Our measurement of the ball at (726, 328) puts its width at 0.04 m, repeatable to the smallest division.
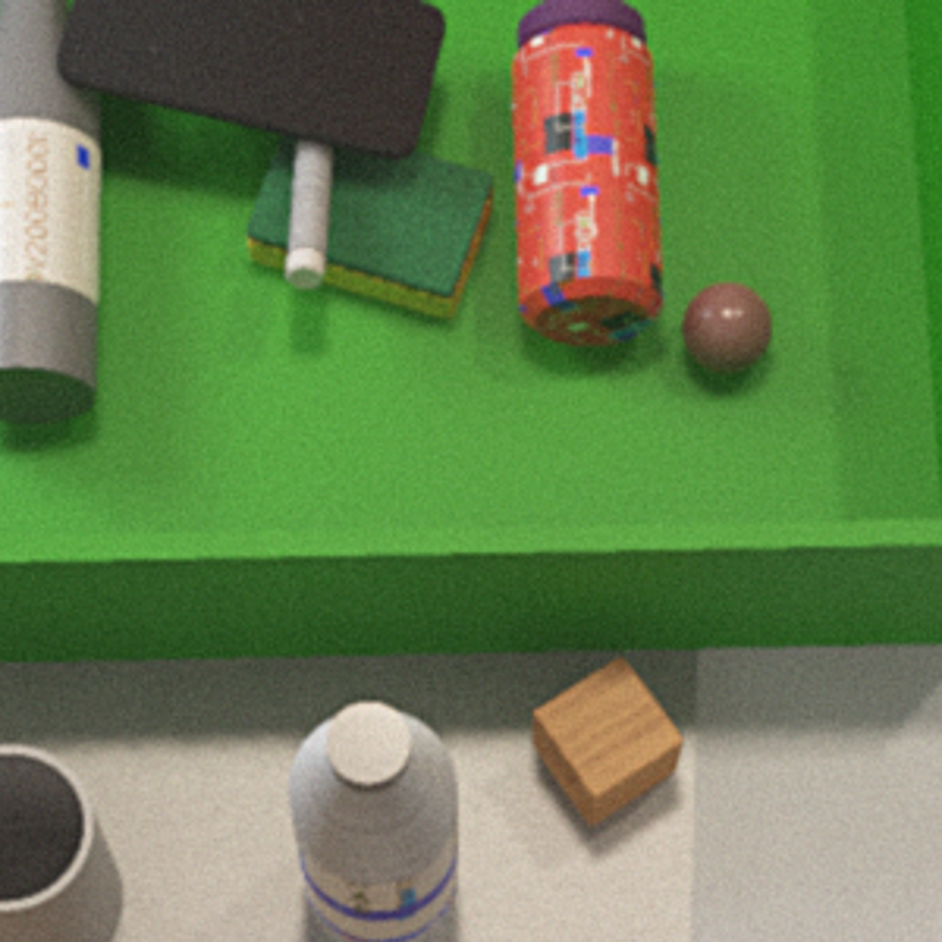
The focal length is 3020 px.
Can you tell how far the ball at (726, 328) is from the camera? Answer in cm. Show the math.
Real size ≈ 4.0 cm (given)
Edge pixels: (682, 328), (770, 328)
Size in the image = 770 - 682 = 88 px
Distance = focal length × real size / size in the image = 3020 × 4.0 / 88 = 137.3 cm
